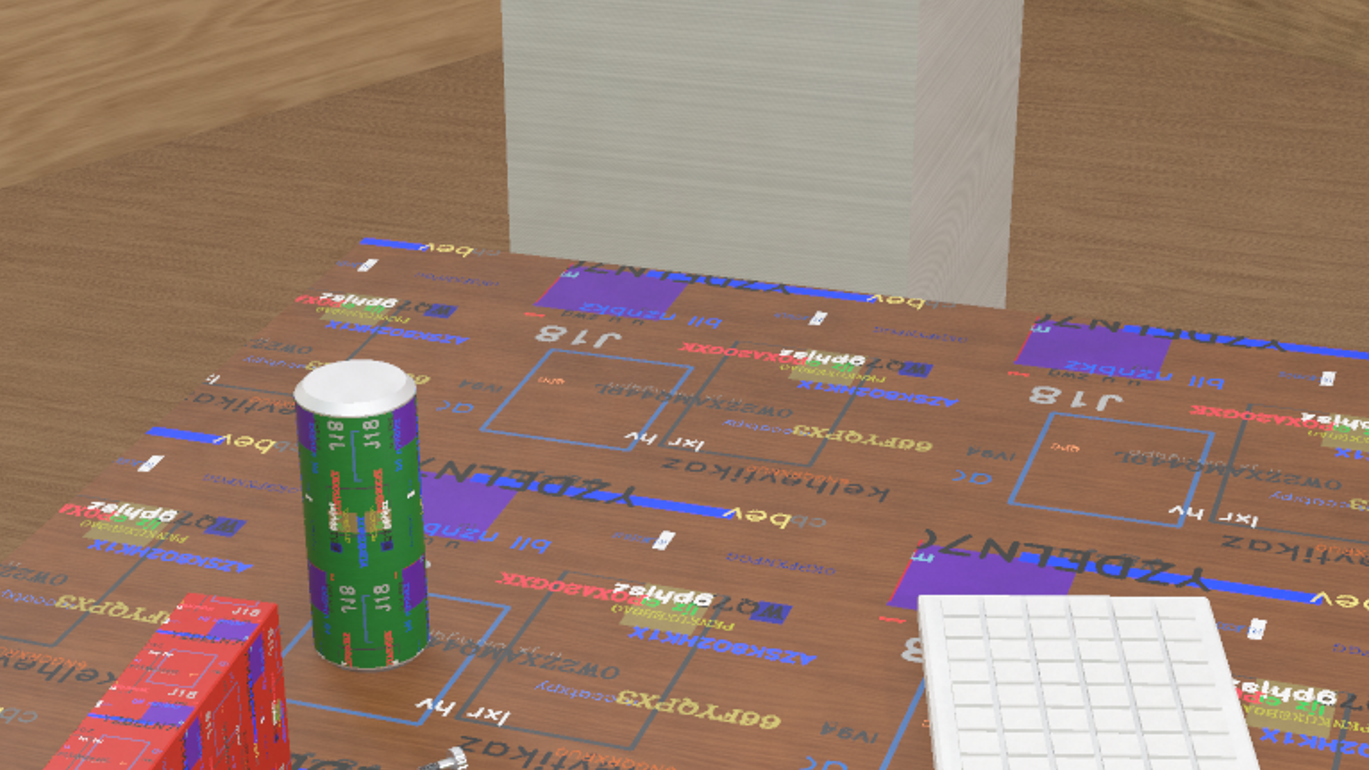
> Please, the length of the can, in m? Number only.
0.14
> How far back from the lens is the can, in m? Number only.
1.17
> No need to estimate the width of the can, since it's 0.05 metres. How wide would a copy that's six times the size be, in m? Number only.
0.3
